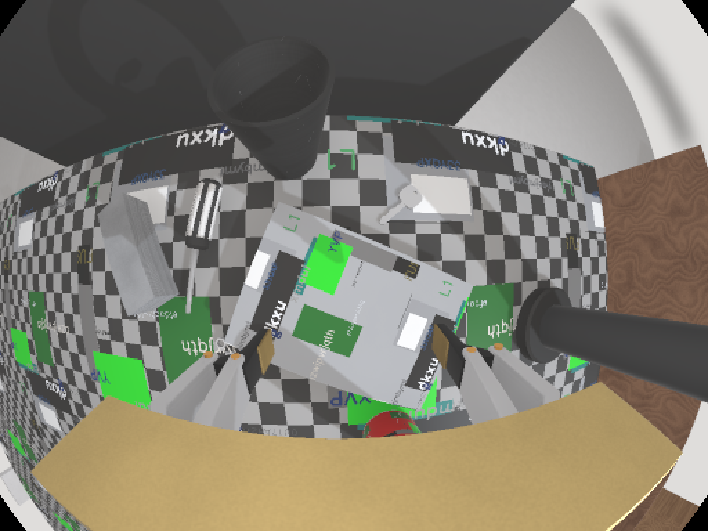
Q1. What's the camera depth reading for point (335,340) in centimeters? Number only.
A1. 19.6

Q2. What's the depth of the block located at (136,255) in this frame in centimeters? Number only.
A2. 16.5

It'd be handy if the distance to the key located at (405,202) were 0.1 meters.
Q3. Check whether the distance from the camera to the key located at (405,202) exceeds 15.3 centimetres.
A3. Yep

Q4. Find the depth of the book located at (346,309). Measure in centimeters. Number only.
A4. 19.7

